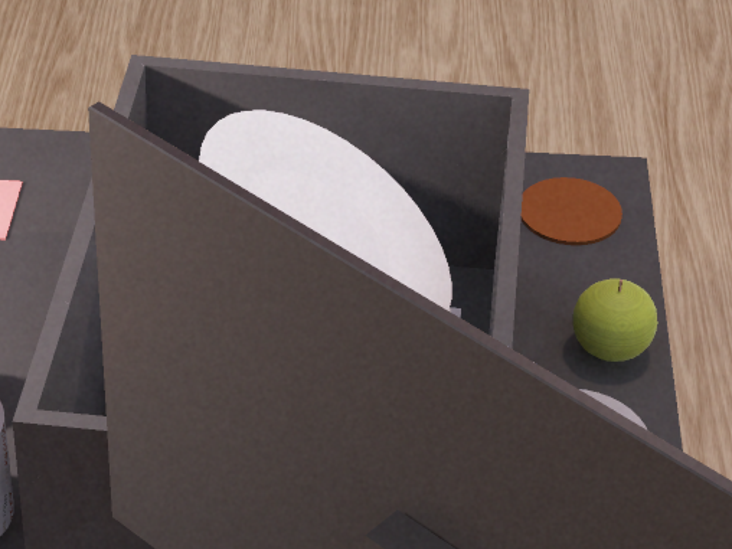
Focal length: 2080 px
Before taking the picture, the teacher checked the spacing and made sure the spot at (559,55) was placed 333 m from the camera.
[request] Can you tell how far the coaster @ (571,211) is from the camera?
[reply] around 171 cm
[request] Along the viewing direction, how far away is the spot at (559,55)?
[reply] 333 m can't be right. It looks like about 333 cm.
